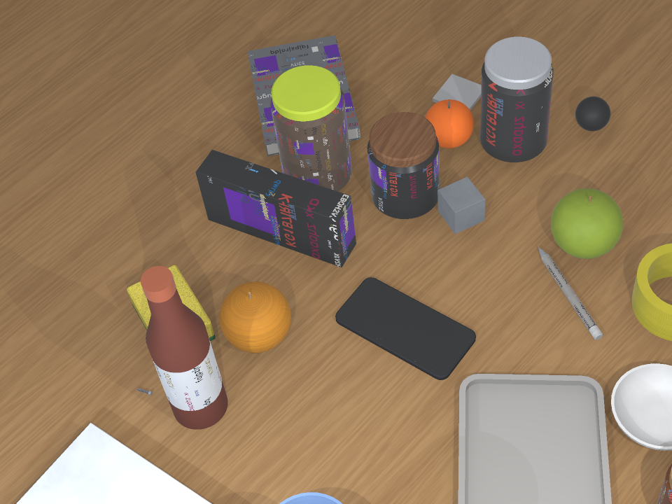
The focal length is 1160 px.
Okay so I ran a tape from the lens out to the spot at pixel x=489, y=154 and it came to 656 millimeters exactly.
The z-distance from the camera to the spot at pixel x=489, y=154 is 656 millimeters.
